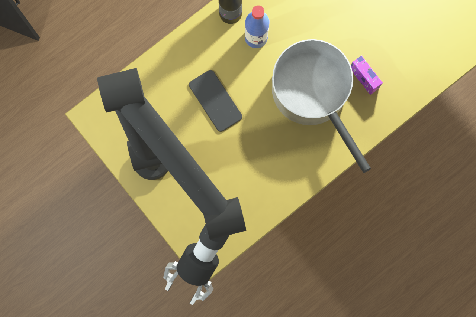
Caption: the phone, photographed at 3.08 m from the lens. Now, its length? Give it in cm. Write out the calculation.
Depth = 308.0 cm (given)
Endpoints: (199, 75), (231, 125)
Apparent span = sqrt((231 - 199)^2 + (125 - 75)^2) = 59 px
Focal length: about 1010 px
True span = depth * apparent span / focal length = 308.0 * 59 / 1010 = 18.0 cm
